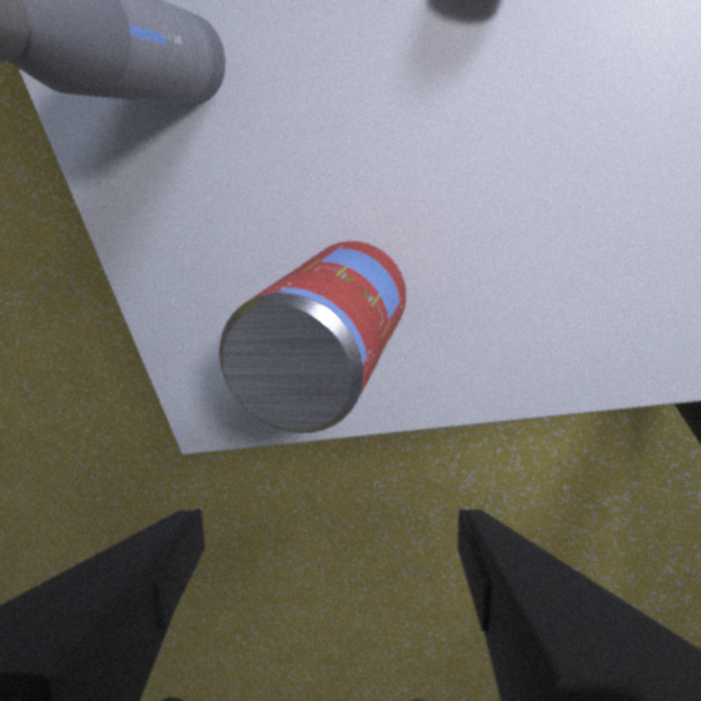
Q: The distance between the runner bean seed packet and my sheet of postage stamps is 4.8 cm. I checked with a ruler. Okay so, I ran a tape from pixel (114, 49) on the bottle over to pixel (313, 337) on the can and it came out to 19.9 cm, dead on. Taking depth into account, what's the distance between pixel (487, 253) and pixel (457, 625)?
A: 182.9 cm
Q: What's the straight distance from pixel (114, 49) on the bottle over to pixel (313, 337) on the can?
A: 19.9 cm
